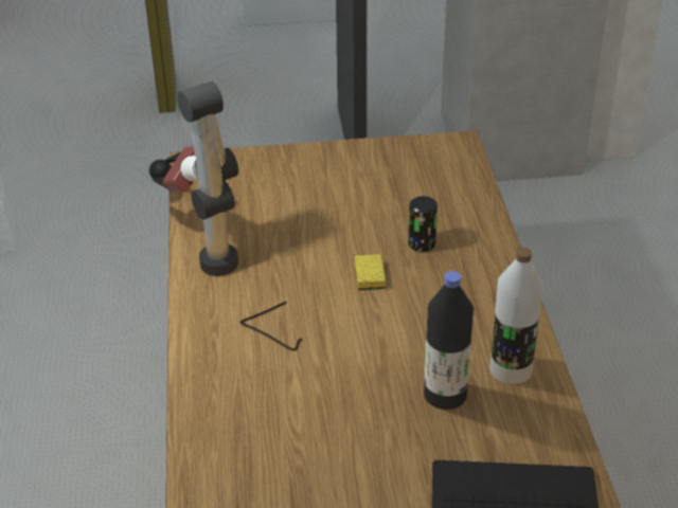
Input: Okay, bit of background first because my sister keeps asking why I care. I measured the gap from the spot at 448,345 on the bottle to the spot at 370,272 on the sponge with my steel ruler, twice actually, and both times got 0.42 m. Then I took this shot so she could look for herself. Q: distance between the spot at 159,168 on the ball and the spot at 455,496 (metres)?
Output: 1.05 m
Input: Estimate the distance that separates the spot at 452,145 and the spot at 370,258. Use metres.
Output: 0.52 m
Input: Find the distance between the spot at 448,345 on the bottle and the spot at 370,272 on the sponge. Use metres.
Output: 0.42 m
